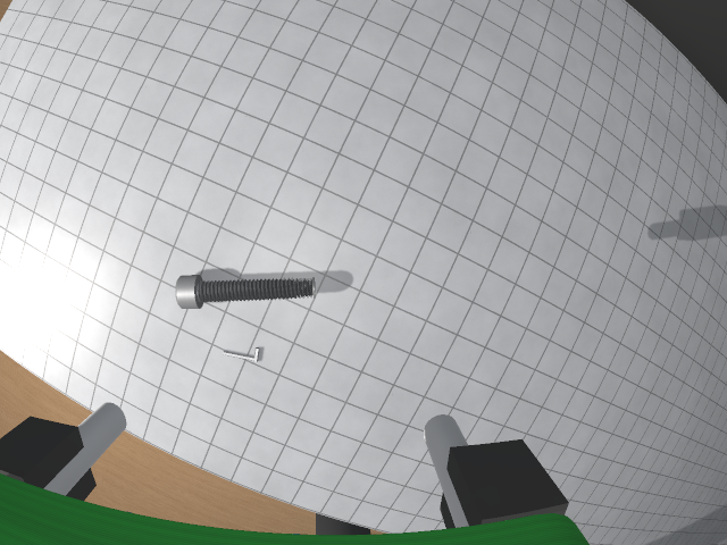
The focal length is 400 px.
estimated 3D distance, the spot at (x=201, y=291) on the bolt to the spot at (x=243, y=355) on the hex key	7.5 centimeters
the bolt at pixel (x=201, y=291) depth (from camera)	33.1 centimeters
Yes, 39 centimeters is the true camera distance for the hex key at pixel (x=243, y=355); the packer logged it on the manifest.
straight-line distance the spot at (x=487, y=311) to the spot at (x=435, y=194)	13.9 centimeters
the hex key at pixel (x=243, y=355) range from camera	39 centimeters
